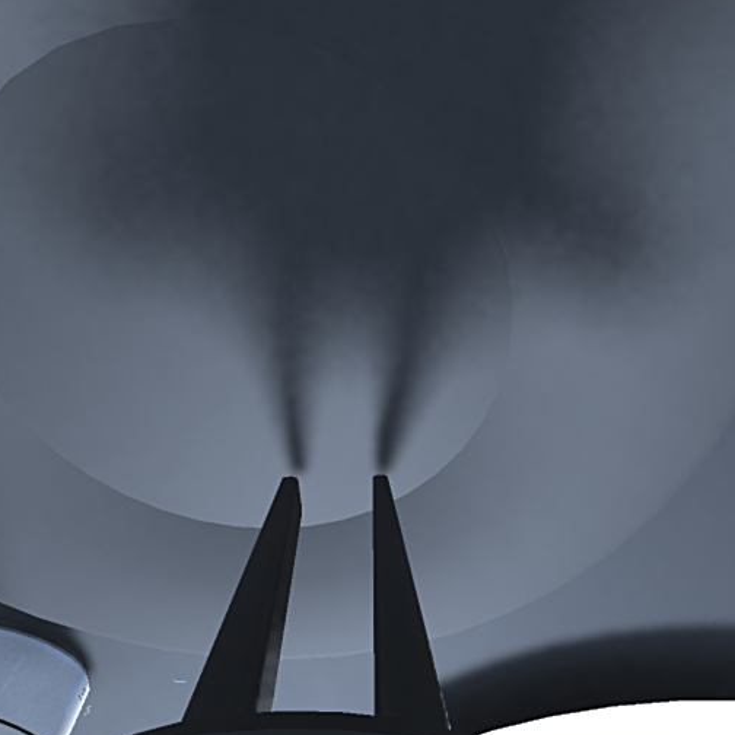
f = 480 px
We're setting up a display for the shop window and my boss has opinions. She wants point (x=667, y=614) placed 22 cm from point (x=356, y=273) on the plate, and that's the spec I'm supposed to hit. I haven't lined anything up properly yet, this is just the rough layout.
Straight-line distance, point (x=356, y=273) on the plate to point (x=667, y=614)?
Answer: 16.7 cm.
